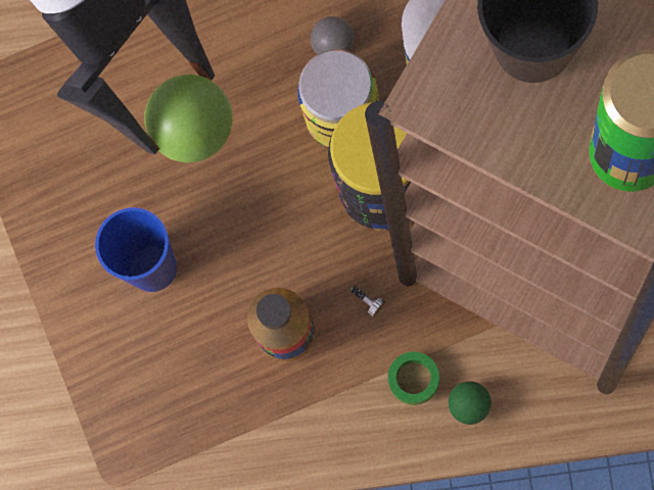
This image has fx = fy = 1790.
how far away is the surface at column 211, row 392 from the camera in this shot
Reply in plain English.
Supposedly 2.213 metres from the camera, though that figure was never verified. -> The distance from the camera to the surface at column 211, row 392 is 1.688 metres.
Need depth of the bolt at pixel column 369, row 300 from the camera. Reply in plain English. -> In camera coordinates, the bolt at pixel column 369, row 300 has a depth of 1.681 metres.
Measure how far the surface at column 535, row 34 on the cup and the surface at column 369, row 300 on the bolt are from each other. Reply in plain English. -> The surface at column 535, row 34 on the cup and the surface at column 369, row 300 on the bolt are 0.551 metres apart.
